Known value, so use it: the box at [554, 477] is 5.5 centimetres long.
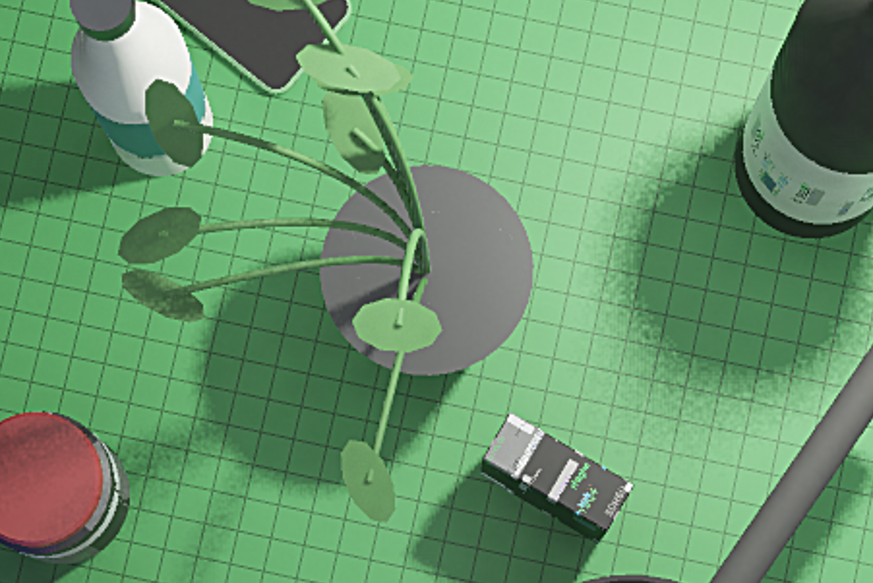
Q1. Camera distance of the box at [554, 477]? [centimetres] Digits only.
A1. 89.6

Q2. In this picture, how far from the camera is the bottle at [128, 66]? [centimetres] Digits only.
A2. 84.9

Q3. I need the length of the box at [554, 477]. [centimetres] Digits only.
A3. 5.5

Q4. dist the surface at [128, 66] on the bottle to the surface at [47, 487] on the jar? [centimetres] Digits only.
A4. 16.2

